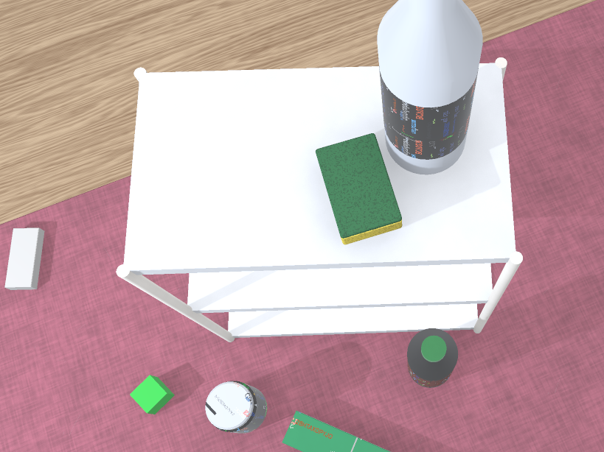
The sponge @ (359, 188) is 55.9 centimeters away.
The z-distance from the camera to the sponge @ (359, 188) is 55.9 centimeters.
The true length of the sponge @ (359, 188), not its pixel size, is 7.3 centimeters.
